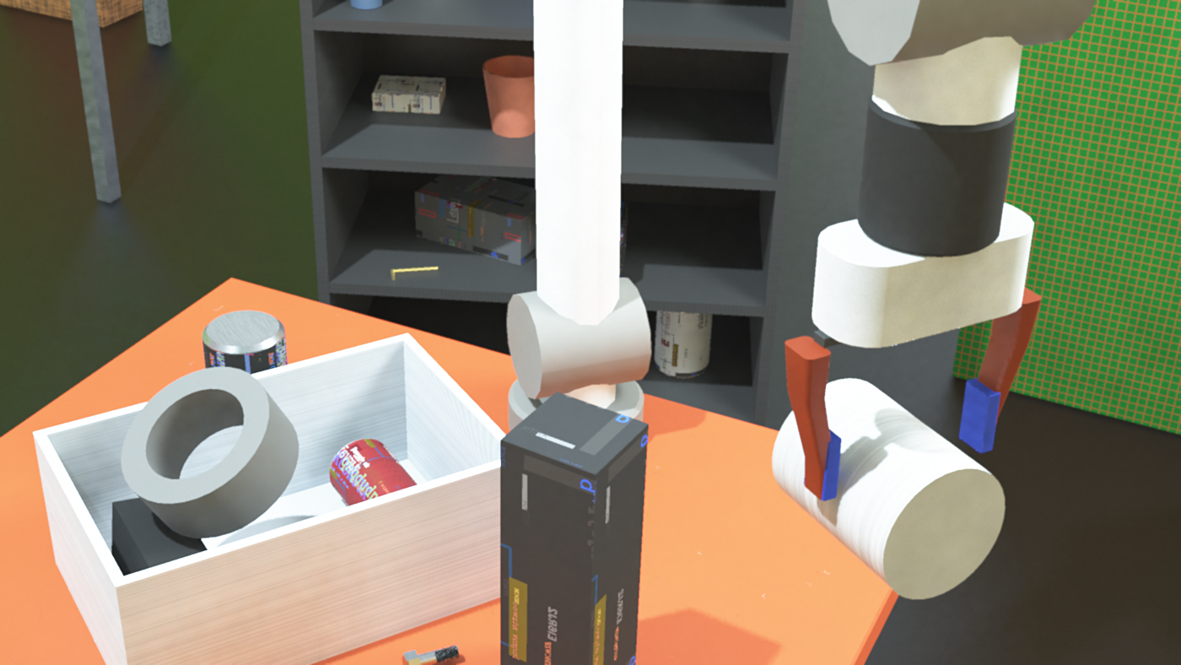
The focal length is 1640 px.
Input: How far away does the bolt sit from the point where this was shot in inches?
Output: 45.5 inches
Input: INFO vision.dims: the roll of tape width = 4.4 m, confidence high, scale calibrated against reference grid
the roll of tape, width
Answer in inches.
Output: That 4.4 m doesn't fit this picture. I'd estimate 4.4 inches.
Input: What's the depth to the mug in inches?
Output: 33.3 inches
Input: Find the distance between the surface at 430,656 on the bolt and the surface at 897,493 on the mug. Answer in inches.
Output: 17.2 inches
